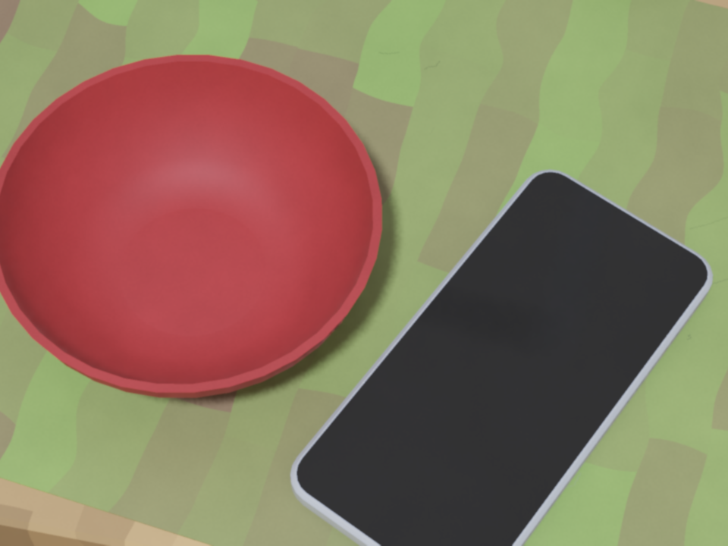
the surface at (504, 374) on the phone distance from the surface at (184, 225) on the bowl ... 13 cm
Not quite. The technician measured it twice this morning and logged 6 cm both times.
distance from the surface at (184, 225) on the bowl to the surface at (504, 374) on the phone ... 6 cm
